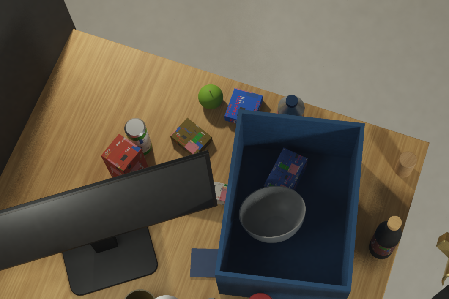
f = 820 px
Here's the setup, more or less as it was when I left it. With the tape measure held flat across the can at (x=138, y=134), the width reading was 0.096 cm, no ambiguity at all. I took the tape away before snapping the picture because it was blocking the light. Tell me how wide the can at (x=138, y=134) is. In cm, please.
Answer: I think there's been a mix-up: it looks like 5 cm, not 0.096 cm.
